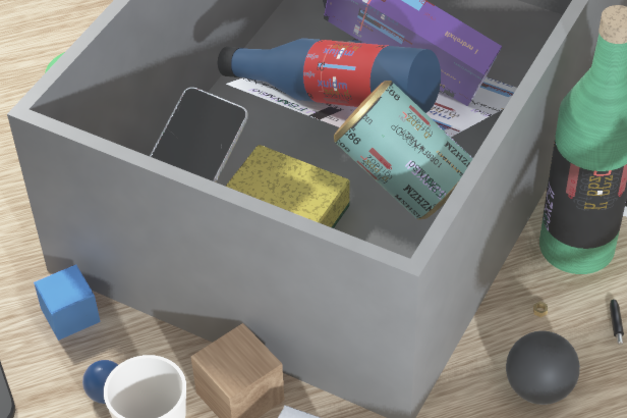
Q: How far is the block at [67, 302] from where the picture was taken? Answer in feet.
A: Around 4.4 feet.
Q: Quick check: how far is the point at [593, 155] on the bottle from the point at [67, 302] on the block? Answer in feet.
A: I get 1.7 feet.
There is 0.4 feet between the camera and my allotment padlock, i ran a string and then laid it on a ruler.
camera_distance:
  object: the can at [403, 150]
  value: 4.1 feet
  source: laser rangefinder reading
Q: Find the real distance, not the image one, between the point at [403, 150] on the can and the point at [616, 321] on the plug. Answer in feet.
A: 1 foot
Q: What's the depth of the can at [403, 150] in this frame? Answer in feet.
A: 4.1 feet from the camera.
